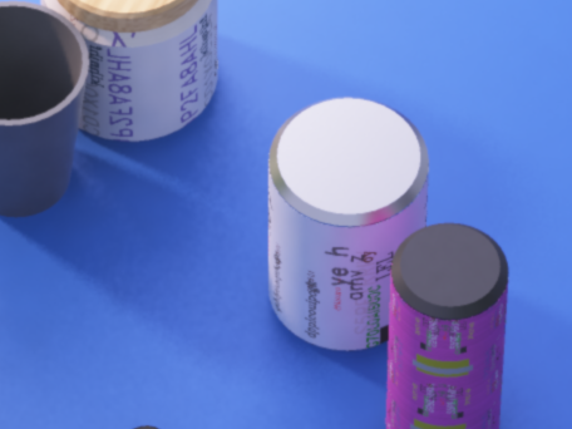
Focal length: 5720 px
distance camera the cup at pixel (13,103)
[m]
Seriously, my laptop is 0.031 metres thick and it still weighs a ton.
2.76 metres.
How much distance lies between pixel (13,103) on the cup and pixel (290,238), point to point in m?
0.19 metres.
